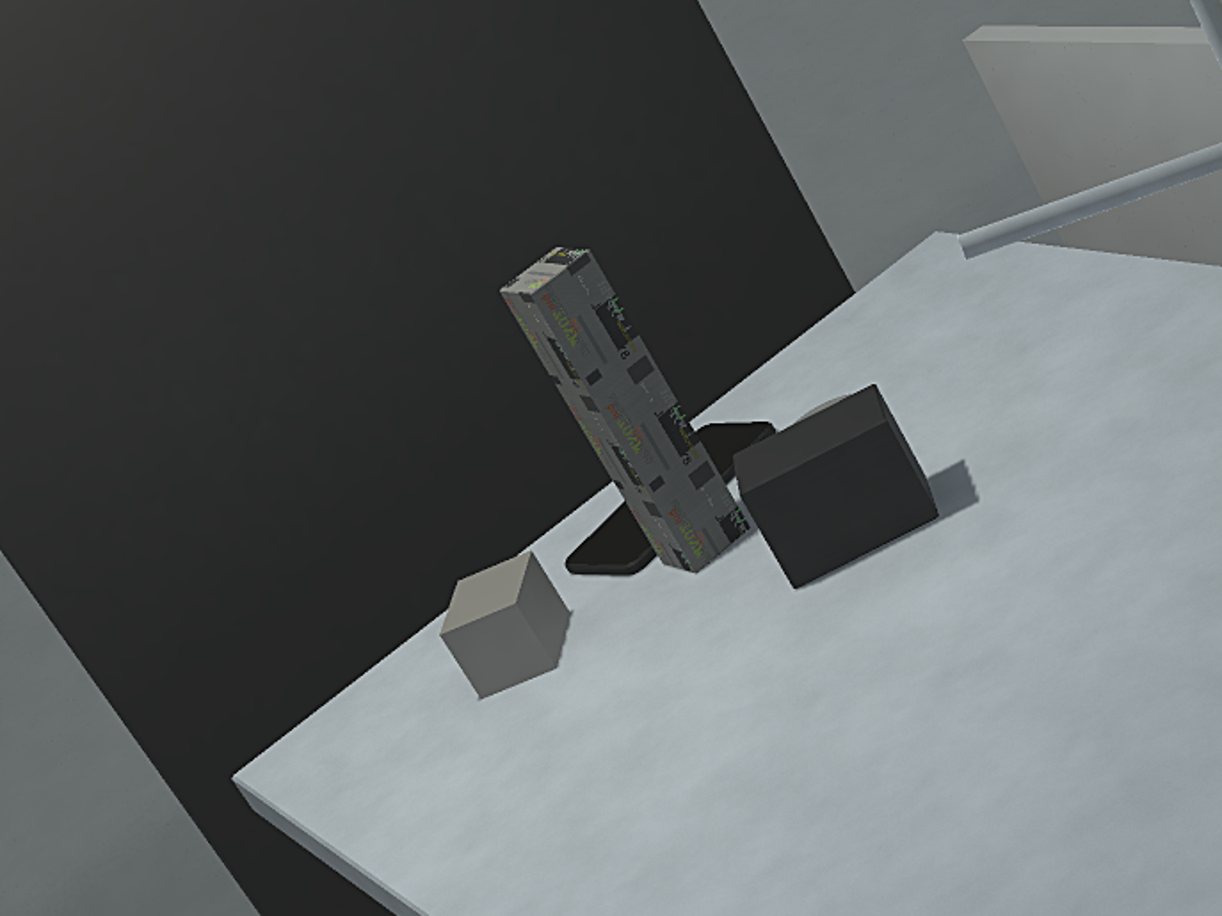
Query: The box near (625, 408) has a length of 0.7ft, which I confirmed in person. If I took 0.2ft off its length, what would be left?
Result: 0.5ft
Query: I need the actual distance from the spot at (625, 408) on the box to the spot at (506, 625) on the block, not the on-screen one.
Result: Approximately 0.5ft
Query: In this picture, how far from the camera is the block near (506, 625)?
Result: Approximately 5.3ft
